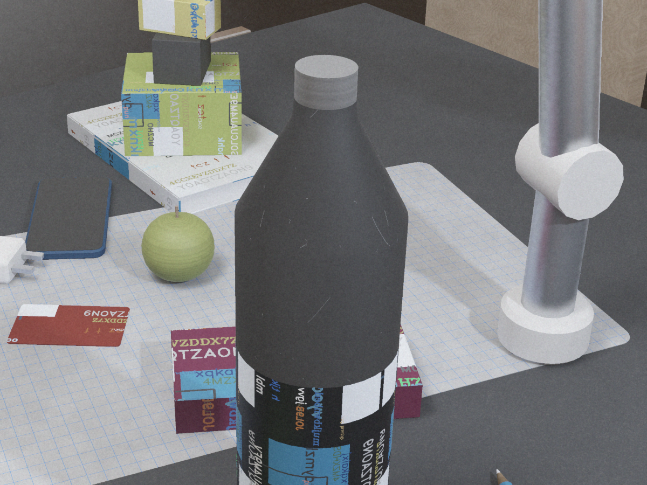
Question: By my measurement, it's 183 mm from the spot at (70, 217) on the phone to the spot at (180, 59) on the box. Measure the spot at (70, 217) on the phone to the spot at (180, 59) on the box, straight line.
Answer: 183 mm

